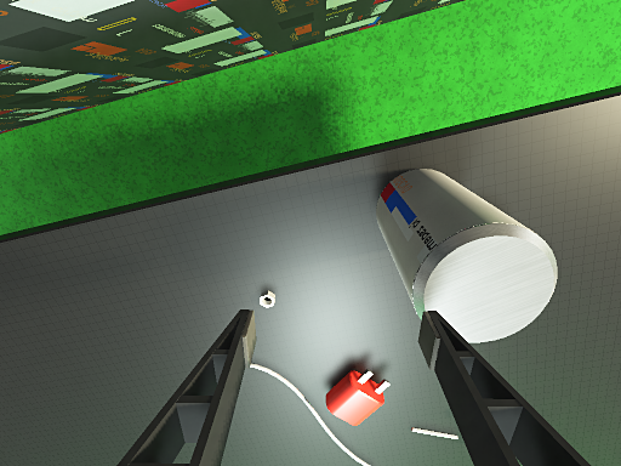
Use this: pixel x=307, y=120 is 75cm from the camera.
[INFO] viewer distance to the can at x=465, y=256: 10.3cm
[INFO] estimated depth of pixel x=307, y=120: 75cm
